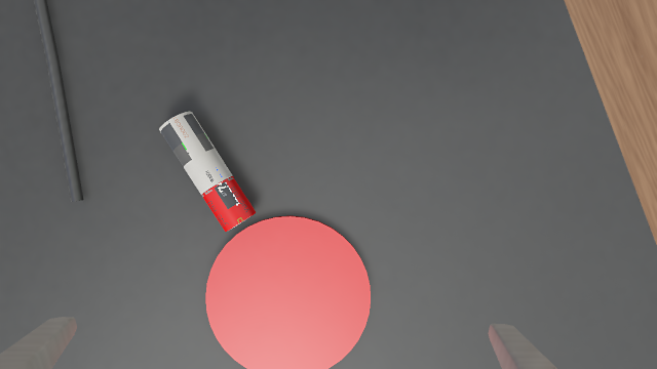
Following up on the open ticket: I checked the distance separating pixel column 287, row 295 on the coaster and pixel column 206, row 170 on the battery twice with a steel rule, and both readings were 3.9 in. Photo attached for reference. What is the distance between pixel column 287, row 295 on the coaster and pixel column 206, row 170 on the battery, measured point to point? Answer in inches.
3.9 in
